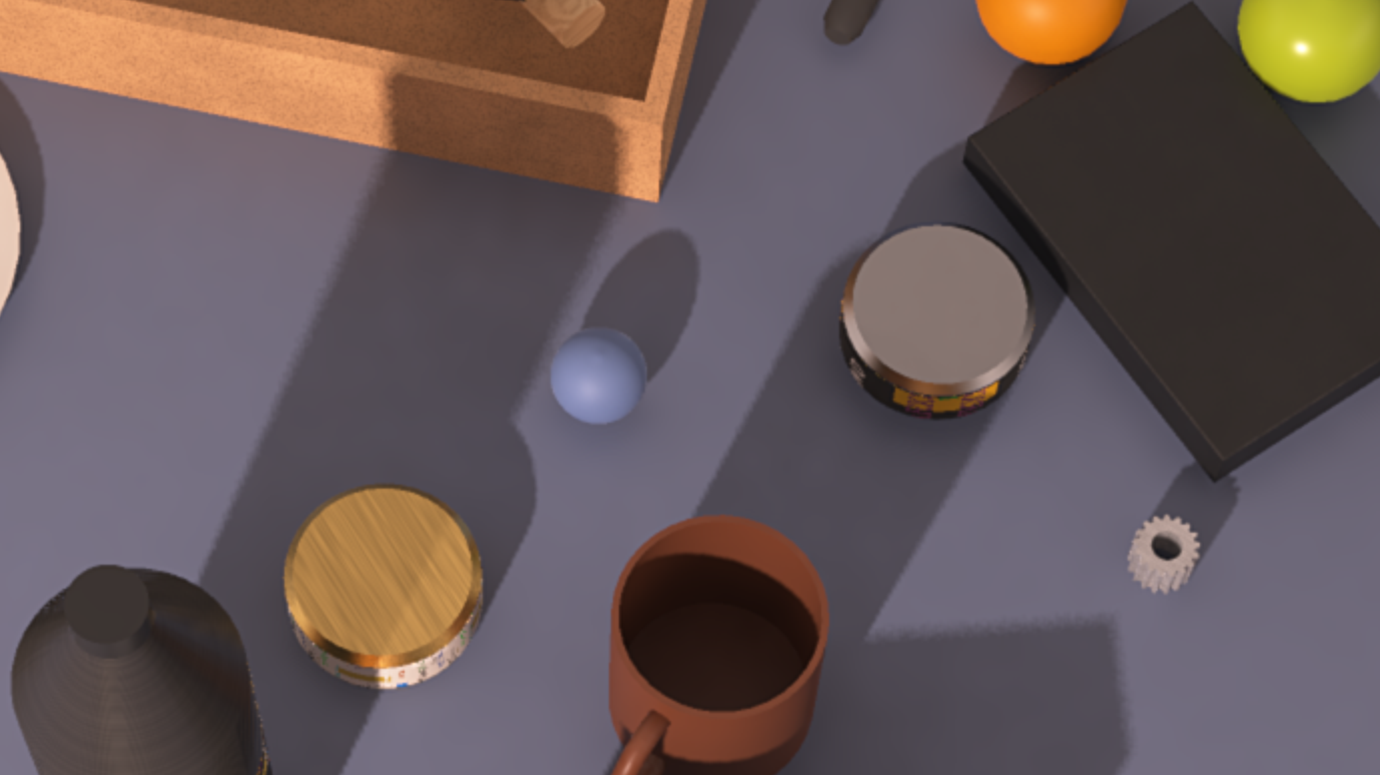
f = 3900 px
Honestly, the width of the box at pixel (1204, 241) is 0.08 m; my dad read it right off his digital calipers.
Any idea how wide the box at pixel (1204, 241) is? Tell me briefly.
Using the given value, 0.08 m.
